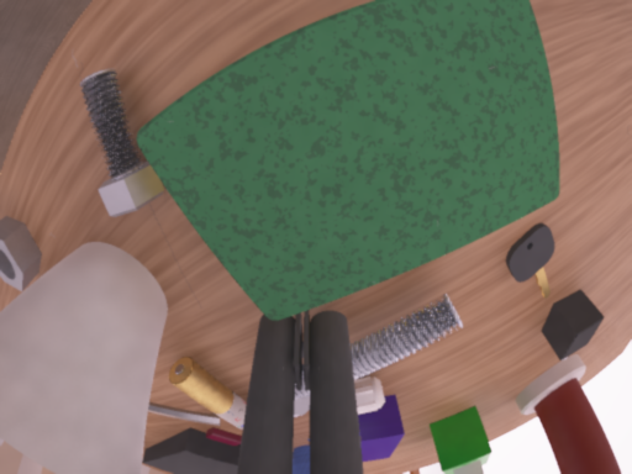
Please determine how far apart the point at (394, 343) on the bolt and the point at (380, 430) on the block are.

approximately 9cm

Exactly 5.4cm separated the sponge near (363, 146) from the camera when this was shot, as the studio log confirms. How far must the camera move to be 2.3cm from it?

3.1cm

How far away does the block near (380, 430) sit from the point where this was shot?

approximately 14.1cm

